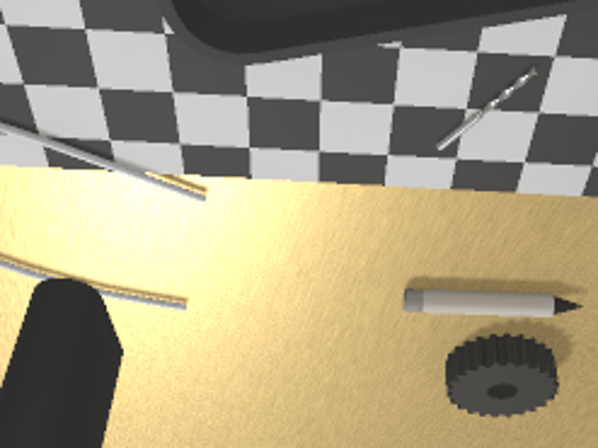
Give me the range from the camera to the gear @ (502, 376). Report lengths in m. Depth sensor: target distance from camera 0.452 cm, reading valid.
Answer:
That 0.452 cm doesn't fit this picture. I'd estimate 0.452 m.
